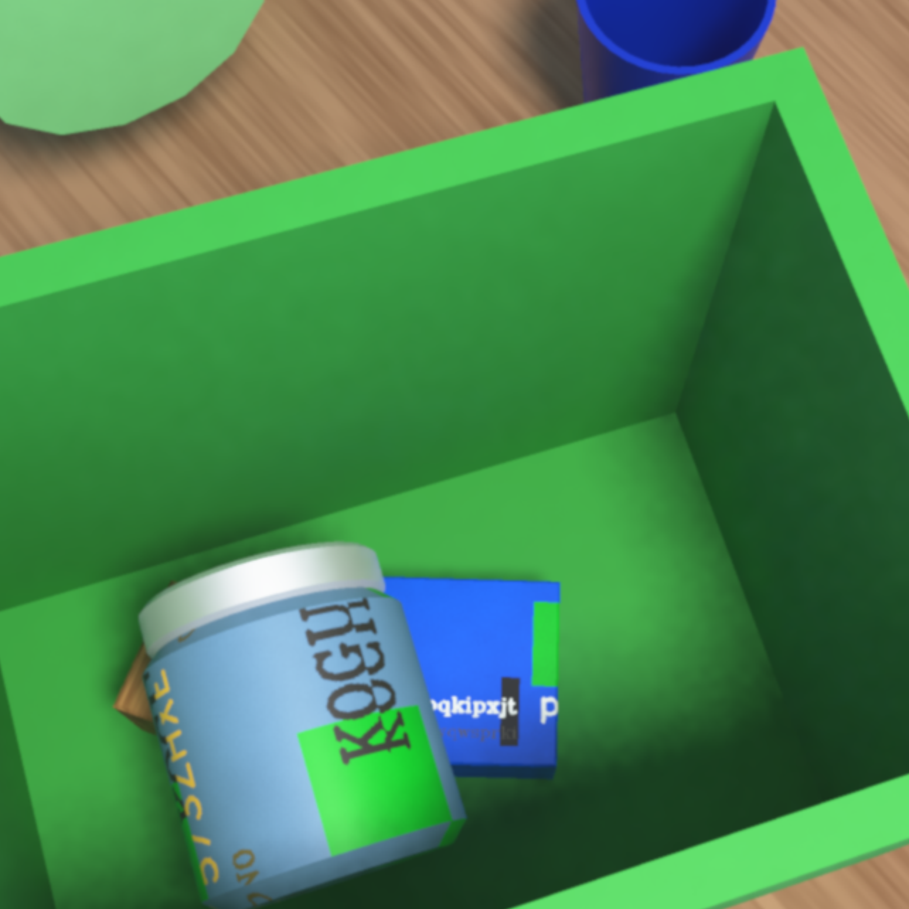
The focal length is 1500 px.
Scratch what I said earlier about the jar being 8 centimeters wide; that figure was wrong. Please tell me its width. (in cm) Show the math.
Distance ≈ 44.9 cm
Edge pixels: (164, 759), (424, 680)
Apparent size = √((424 - 164)² + (759 - 680)²) = 272 px
Physical size = distance × apparent size / focal length = 44.9 × 272 / 1500 = 8.1 cm
